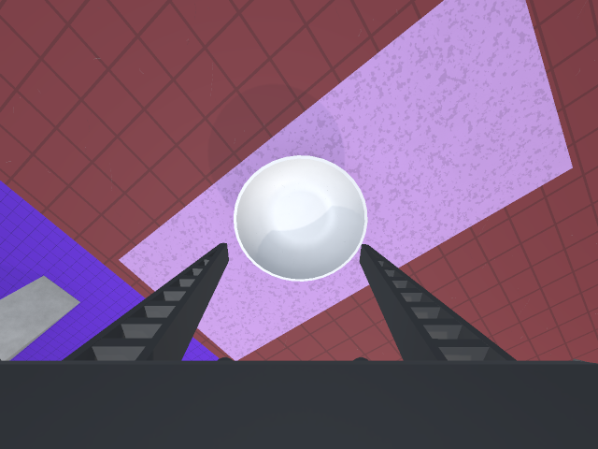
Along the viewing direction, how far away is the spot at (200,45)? approx. 213 mm
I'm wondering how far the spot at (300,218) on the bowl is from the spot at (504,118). approx. 236 mm
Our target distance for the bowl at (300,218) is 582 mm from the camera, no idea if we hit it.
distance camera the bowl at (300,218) approx. 270 mm
